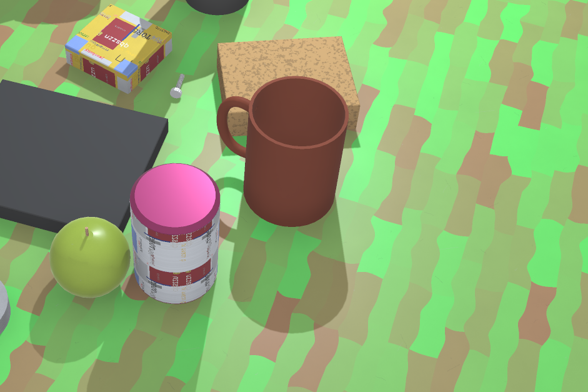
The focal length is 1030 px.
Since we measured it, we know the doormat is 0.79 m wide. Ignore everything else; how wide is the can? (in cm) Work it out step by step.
Depth: about 84.1 cm
Edges: (132, 233), (219, 233)
Apparent size = 219 - 132 = 87 px
Real size = depth * apparent size / focal length = 84.1 * 87 / 1030 = 7.1 cm
